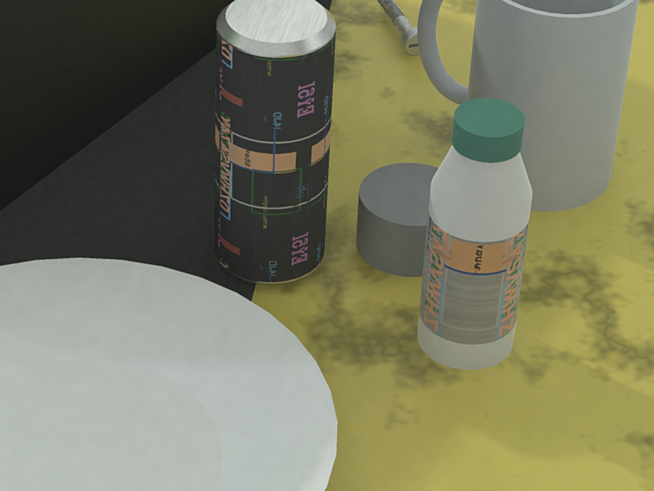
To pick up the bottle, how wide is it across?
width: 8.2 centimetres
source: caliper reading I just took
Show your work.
Real size ≈ 8.2 cm (your figure)
No estimate is needed, so the answer is 8.2 cm.
